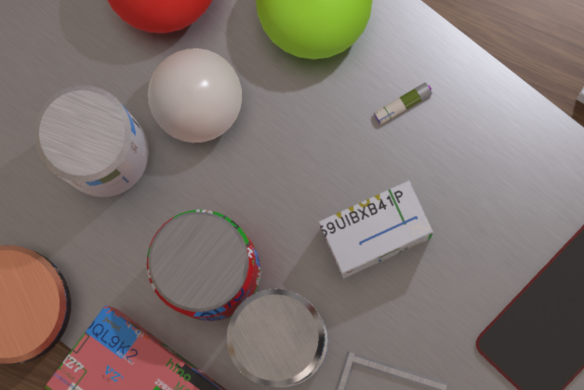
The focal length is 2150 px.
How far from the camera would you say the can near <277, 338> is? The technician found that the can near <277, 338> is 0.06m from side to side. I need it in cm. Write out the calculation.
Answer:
True size = 6.0 cm, as given
Opposite edges: (227, 337), (326, 337)
Apparent size = 326 - 227 = 99 px
Depth = focal length * true size / apparent size = 2150 * 6.0 / 99 = 130.3 cm
